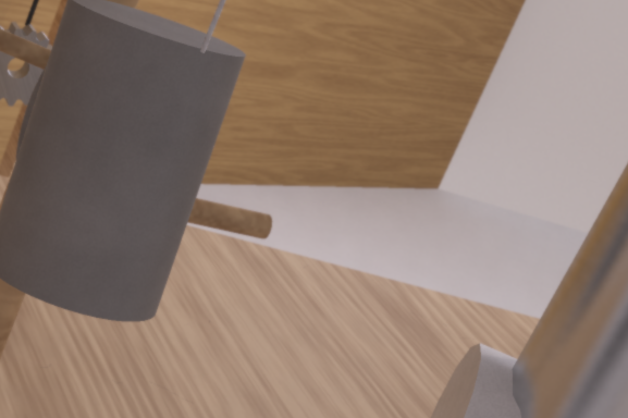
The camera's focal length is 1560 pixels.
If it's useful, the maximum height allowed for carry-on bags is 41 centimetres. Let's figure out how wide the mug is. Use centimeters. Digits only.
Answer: 6.6
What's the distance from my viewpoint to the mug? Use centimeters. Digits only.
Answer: 52.2
